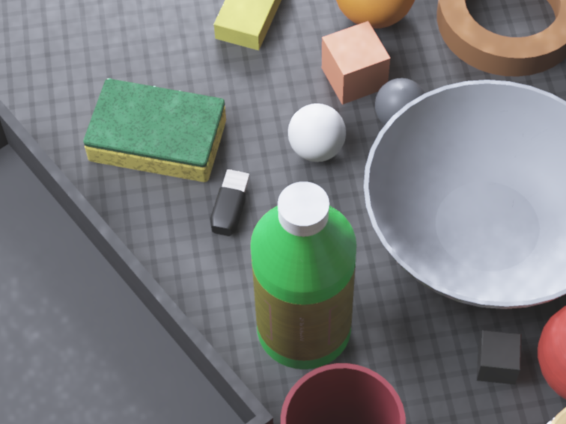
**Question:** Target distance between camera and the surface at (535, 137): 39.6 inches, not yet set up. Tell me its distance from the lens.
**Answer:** 38.1 inches

